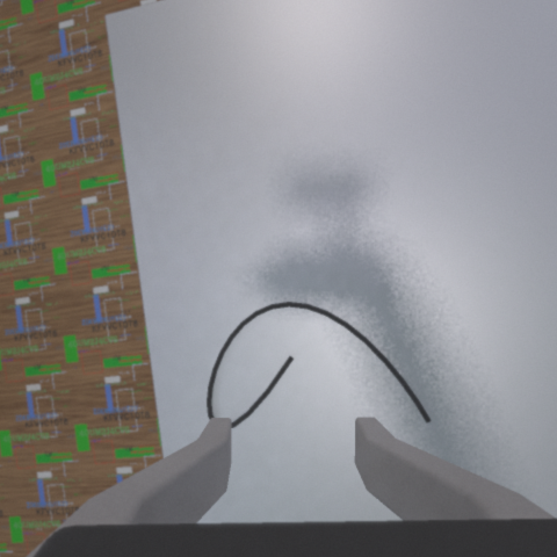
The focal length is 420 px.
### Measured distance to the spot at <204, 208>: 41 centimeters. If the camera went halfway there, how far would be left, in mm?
205 mm

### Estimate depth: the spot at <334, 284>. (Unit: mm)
390 mm

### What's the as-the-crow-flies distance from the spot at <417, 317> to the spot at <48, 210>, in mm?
1485 mm

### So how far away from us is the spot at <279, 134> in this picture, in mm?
394 mm

